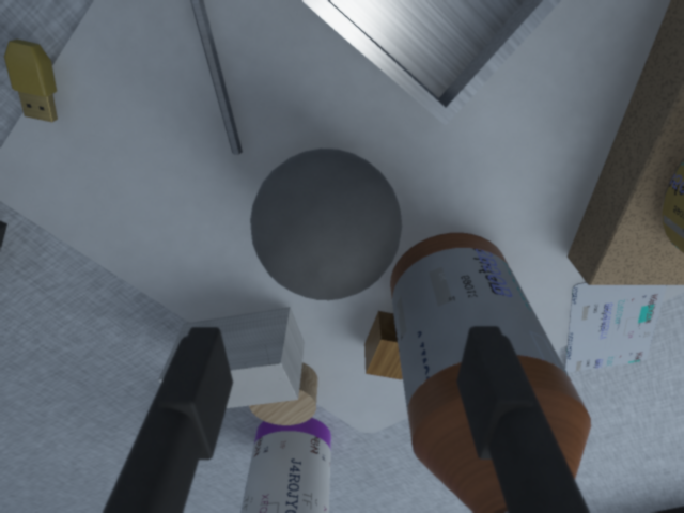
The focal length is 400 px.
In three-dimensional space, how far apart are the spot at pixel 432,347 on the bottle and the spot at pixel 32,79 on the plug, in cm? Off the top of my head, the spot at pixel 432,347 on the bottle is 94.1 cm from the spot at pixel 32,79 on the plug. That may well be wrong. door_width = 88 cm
about 20.1 cm

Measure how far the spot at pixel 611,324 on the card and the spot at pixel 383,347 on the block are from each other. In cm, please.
about 15.3 cm

